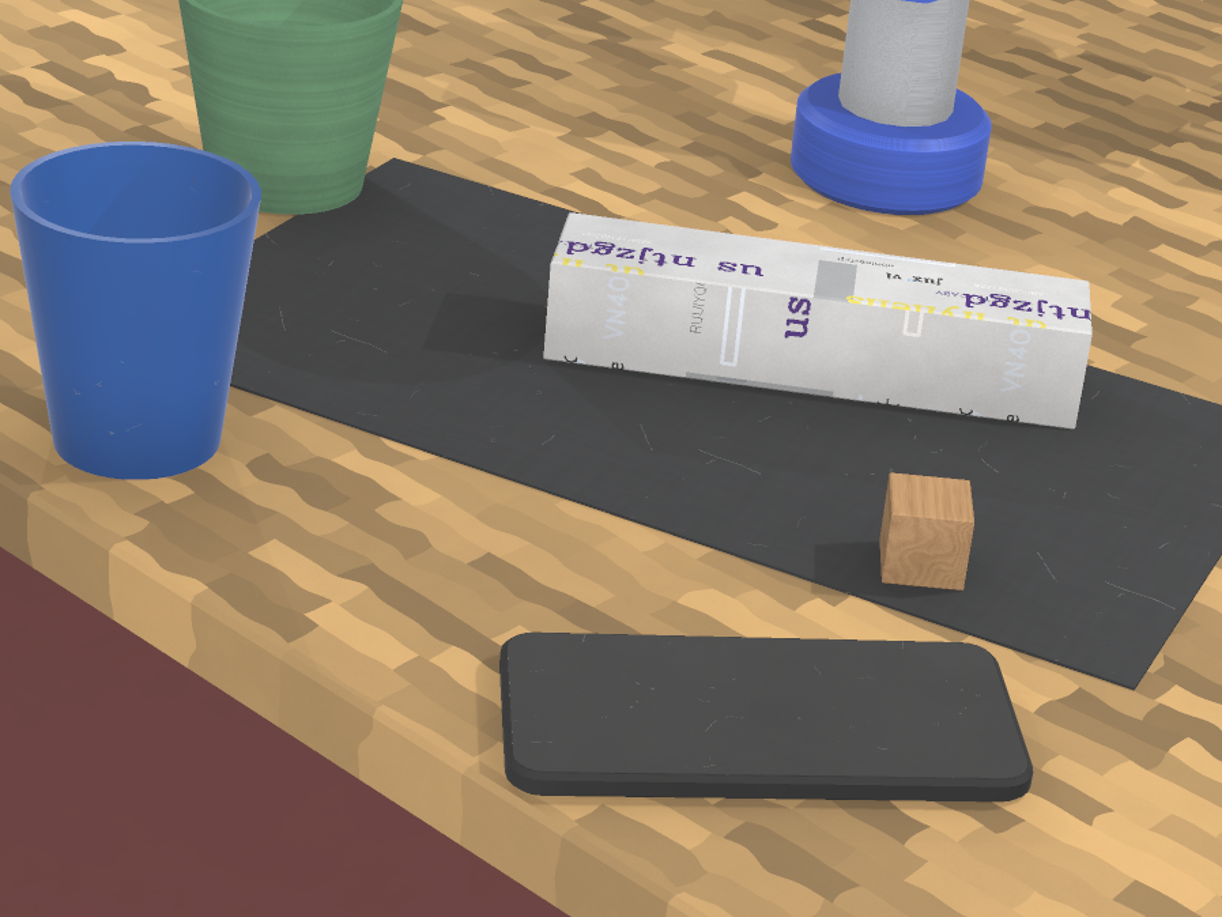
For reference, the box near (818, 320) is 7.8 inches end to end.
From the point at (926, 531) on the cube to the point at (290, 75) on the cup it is 13.3 inches.
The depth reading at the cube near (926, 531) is 34.9 inches.
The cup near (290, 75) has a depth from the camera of 41.5 inches.
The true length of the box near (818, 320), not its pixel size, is 7.8 inches.
